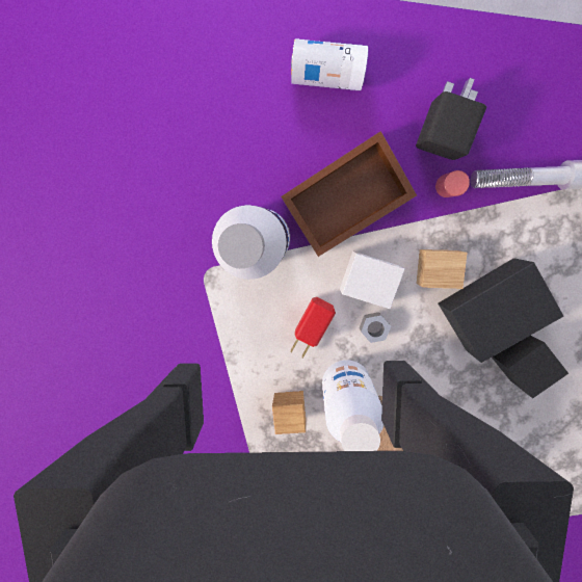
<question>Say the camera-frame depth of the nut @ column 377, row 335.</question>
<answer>About 37.3 cm.</answer>
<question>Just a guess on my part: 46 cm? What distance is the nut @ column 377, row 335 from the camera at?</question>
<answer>About 37.3 cm.</answer>
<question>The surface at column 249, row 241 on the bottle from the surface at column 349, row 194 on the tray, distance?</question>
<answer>About 14.6 cm.</answer>
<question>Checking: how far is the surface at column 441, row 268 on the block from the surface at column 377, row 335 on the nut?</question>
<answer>About 8.7 cm.</answer>
